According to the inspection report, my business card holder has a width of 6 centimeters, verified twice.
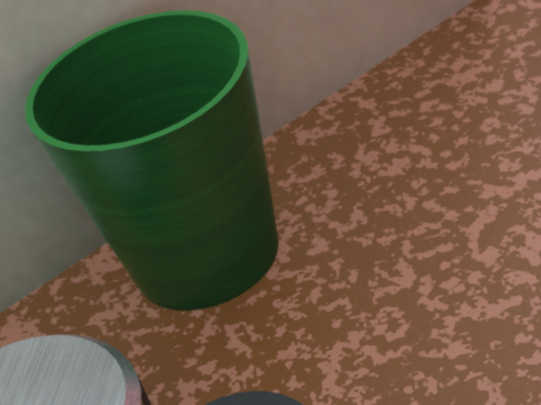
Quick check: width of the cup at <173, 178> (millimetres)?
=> 75 mm
